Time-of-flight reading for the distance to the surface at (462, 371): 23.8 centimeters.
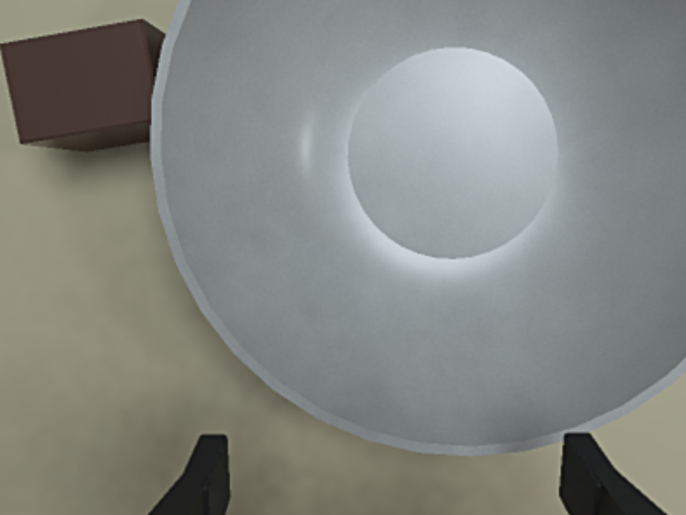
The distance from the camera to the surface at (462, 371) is 23.8 centimeters.
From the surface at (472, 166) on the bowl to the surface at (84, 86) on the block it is 14.1 centimeters.
